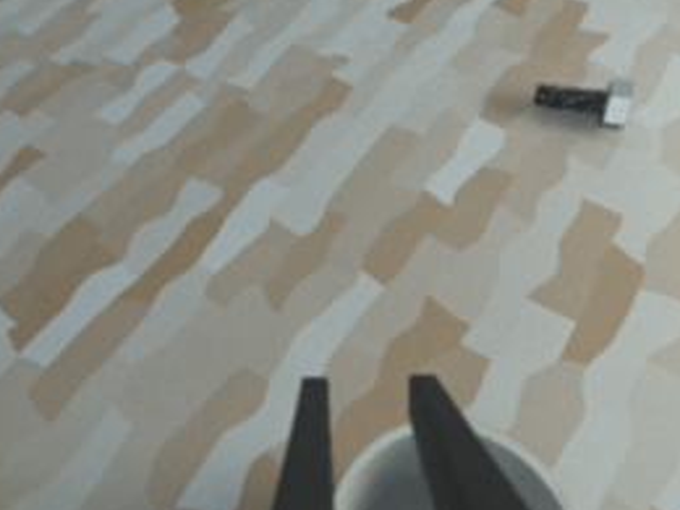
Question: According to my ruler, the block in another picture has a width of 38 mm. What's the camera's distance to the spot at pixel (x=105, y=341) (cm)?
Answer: 29.4

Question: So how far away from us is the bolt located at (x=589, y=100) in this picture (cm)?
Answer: 33.3

